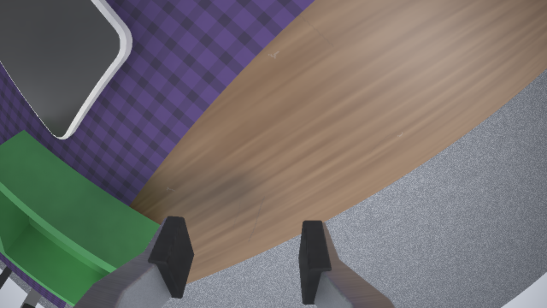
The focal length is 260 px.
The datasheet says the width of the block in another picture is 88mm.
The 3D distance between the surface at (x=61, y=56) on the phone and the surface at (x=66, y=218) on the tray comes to 77mm.
